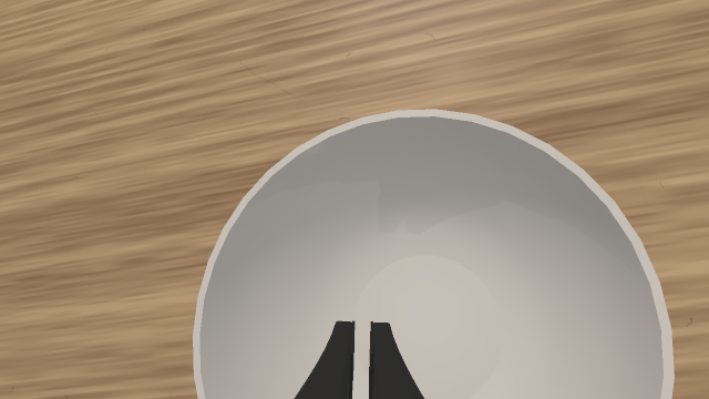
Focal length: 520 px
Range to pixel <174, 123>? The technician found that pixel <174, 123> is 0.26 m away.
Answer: The range from the camera to pixel <174, 123> is 0.26 m.
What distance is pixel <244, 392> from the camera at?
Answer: Along the camera's viewing axis, pixel <244, 392> is 0.184 m out.
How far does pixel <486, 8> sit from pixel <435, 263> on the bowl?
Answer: Going straight from pixel <435, 263> on the bowl to pixel <486, 8> covers 0.117 m.
